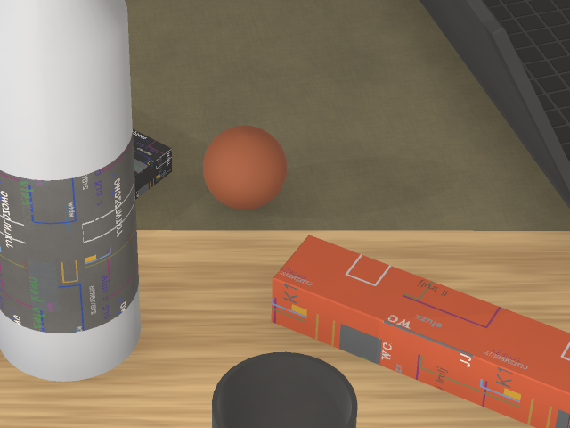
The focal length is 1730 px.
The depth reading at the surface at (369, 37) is 1315 mm.
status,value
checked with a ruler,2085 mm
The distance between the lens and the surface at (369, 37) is 2085 mm.
